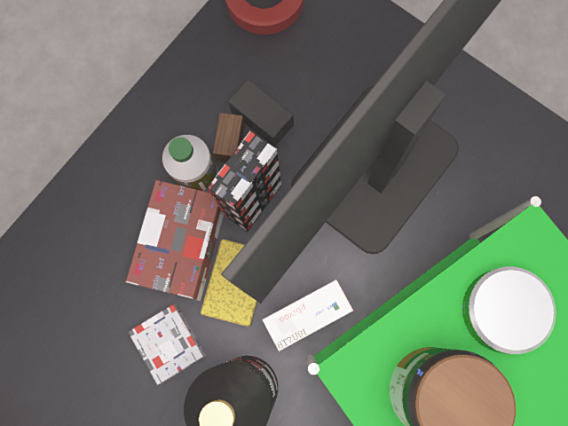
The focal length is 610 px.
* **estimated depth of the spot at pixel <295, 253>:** 670 mm
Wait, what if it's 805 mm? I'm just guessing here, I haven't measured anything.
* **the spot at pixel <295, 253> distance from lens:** 670 mm
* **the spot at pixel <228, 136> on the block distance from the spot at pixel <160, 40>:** 1226 mm
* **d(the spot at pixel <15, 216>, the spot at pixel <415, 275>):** 1422 mm
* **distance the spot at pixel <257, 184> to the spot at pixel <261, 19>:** 307 mm
